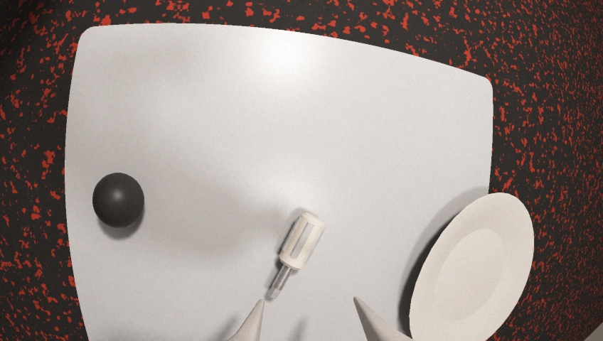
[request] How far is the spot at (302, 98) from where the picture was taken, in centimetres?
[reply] 23.9 cm
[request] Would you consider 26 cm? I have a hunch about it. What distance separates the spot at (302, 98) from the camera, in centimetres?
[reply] 23.9 cm
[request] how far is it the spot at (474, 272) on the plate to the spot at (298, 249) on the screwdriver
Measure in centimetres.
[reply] 23.2 cm
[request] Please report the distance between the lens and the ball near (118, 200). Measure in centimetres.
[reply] 17.5 cm
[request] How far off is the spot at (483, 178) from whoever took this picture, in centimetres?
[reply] 29 cm
